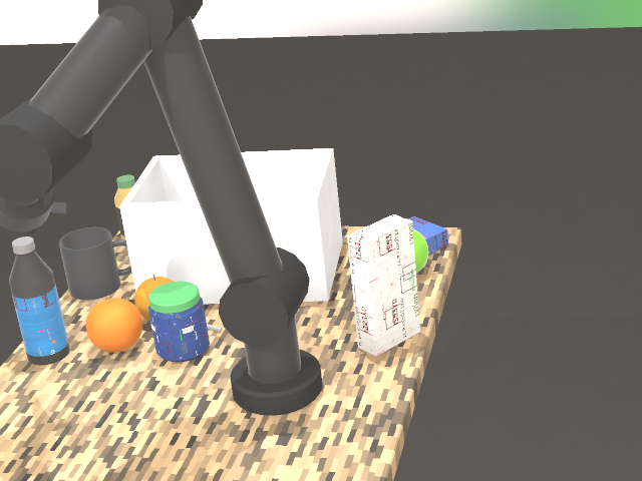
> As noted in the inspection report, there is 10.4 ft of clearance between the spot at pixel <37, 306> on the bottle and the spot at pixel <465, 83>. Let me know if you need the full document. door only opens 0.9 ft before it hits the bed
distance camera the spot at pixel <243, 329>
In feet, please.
3.8 ft
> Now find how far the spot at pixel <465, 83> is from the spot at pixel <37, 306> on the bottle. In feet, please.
10.4 ft
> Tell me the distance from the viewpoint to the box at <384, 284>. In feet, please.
4.1 ft
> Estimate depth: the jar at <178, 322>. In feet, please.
4.2 ft
